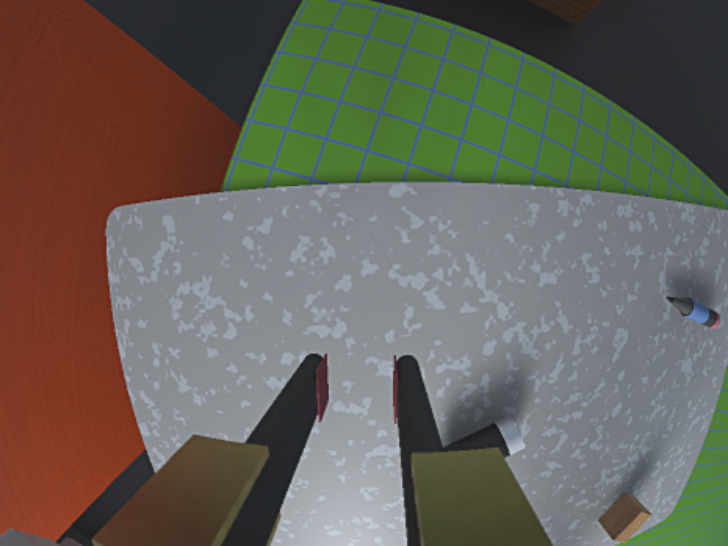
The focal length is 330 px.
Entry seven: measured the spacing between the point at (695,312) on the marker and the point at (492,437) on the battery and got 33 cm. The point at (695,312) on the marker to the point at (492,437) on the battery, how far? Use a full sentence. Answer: In the real scene, the point at (695,312) on the marker and the point at (492,437) on the battery are separated by 33 cm, point to point.
